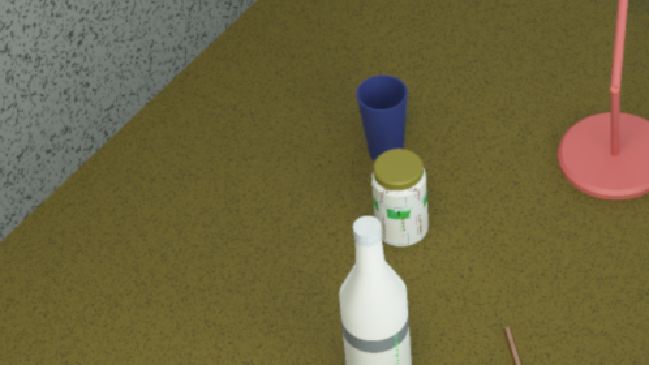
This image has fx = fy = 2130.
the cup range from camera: 274 cm
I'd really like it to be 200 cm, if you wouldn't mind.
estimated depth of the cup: 274 cm
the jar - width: 6 cm
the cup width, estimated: 6 cm
